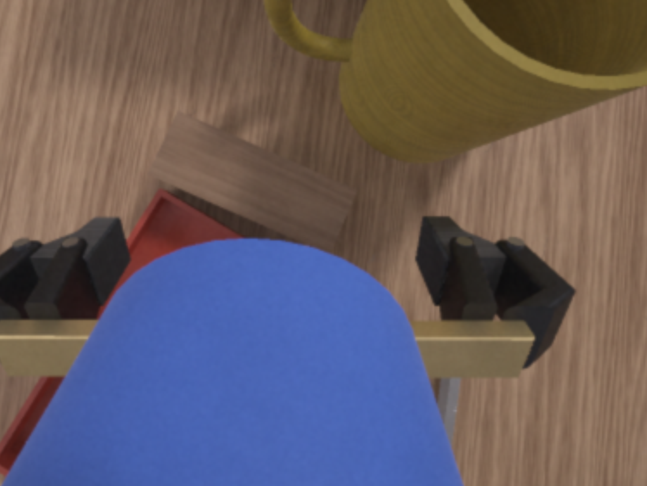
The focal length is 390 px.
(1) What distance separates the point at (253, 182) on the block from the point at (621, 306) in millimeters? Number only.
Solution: 194
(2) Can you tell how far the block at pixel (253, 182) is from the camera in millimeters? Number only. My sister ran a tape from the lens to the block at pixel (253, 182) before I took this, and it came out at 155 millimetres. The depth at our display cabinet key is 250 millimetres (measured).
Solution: 155
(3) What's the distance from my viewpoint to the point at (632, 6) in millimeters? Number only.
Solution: 120
